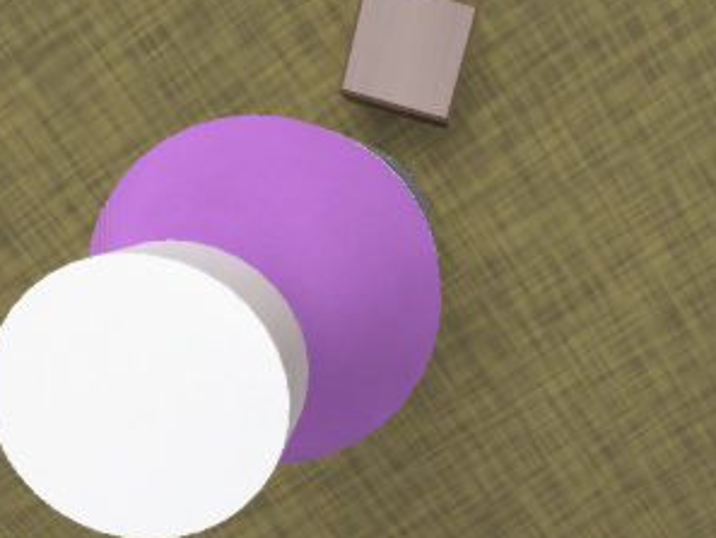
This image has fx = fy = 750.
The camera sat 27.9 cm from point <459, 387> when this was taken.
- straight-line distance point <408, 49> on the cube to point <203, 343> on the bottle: 17.4 cm
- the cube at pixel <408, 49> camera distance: 23 cm
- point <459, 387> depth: 27.9 cm
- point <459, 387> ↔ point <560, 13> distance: 13.7 cm
